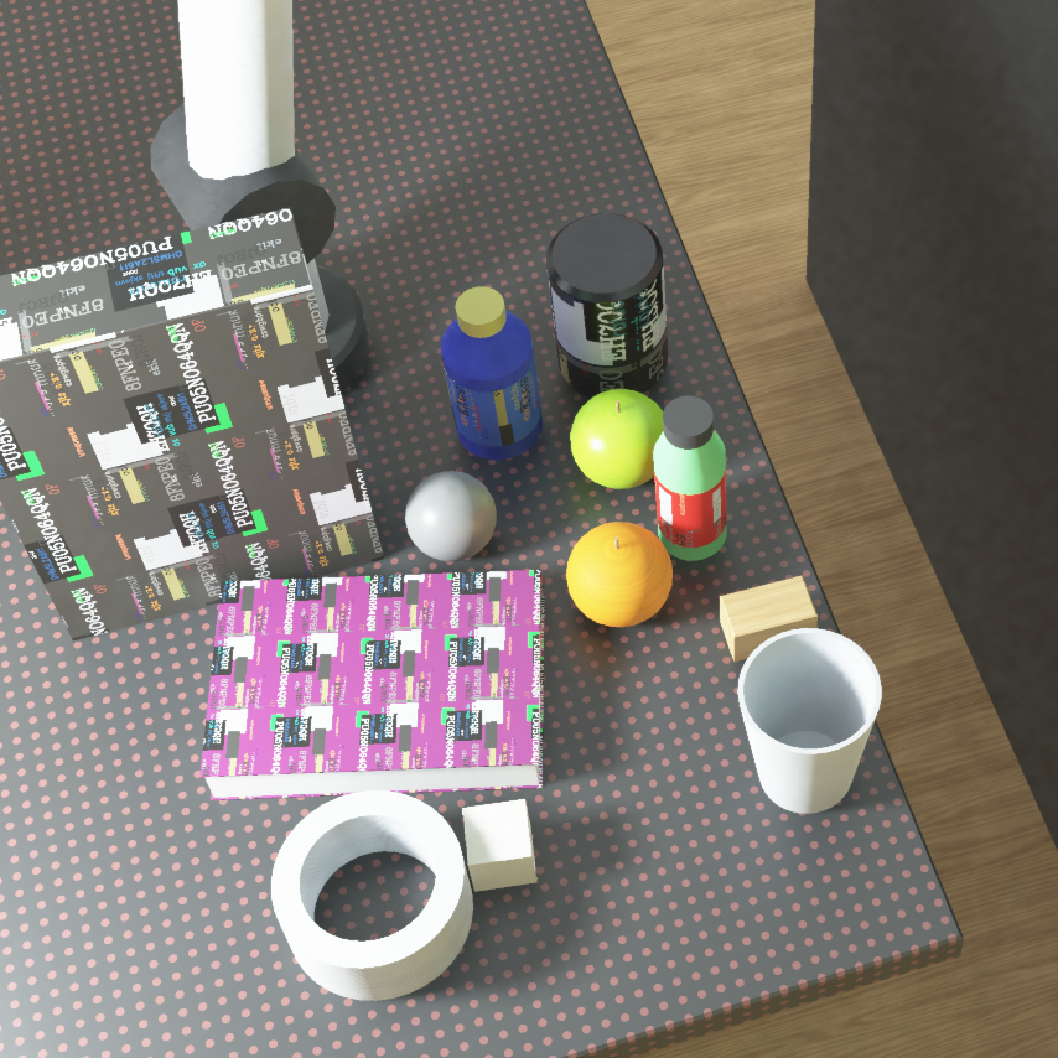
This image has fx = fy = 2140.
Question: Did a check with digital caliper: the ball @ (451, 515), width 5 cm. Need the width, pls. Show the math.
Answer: True size = 5.0 cm (from the question)
Answer: 5.0 cm
